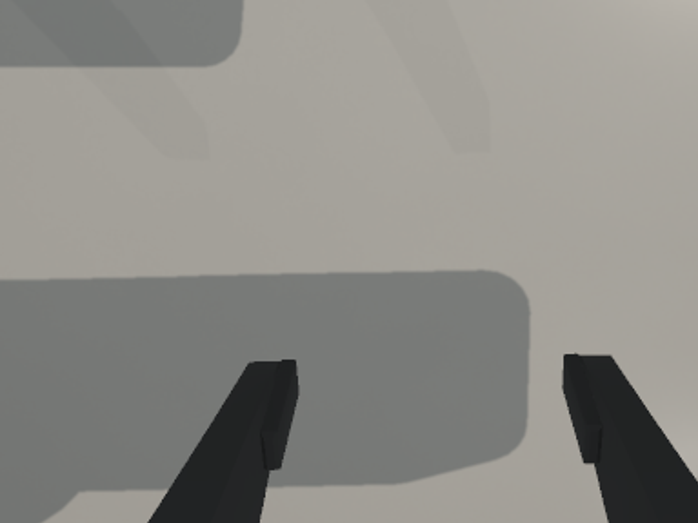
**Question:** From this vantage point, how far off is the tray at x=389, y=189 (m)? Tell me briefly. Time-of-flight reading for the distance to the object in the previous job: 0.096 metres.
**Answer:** Around 0.123 metres.

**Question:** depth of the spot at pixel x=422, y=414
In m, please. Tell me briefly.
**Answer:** Looks like 0.139 metres.

